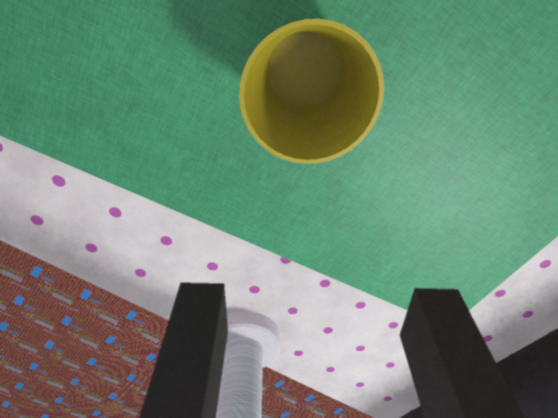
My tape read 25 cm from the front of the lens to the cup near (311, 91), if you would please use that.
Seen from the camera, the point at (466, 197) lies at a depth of 30 cm.
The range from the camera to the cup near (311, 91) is 25 cm.
